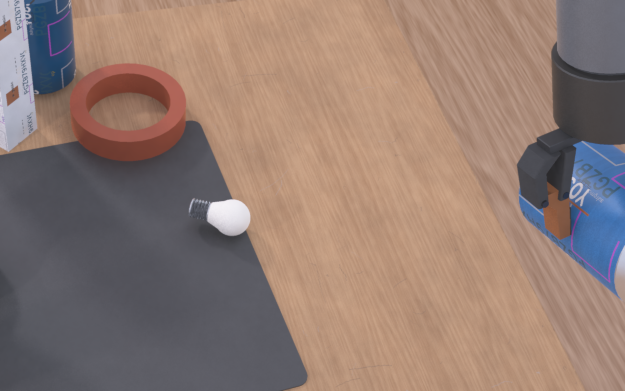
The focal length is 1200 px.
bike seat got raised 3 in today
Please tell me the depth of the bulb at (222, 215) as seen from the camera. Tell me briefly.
Depth: 39.2 in.
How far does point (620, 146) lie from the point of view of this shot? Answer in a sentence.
Point (620, 146) sits about 91.4 in away.
